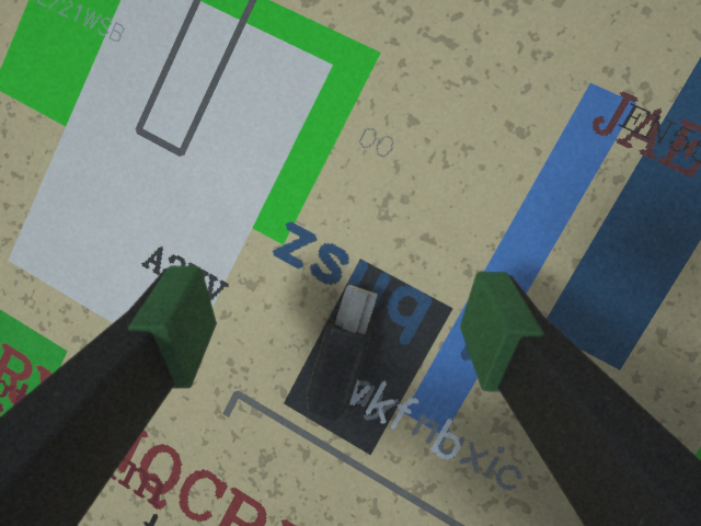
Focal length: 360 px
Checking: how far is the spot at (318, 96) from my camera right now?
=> about 0.138 m
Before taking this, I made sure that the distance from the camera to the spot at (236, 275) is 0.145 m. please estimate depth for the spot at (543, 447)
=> about 0.076 m
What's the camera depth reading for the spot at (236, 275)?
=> 0.145 m
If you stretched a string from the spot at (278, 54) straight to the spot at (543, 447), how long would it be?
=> about 0.154 m
